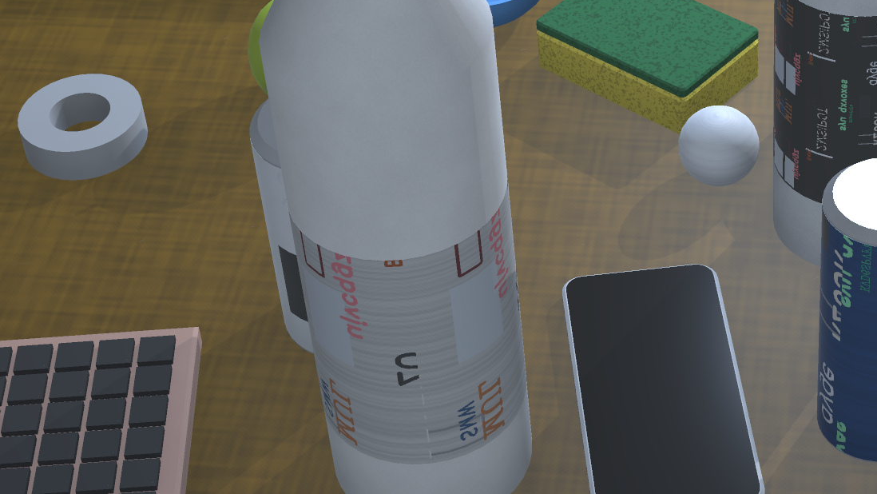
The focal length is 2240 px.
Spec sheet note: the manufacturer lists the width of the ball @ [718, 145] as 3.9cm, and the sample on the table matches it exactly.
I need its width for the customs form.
3.9cm
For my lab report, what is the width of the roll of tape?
6.3cm
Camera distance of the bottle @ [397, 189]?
82.9cm
